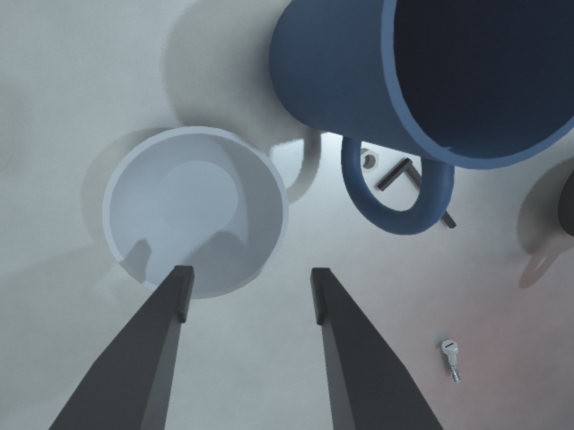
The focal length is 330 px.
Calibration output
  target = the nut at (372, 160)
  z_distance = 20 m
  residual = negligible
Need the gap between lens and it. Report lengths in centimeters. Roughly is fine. It looks closer to 20 cm, so I'd double-check that 20 m.
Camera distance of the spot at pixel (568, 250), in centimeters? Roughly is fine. Approximately 29 cm
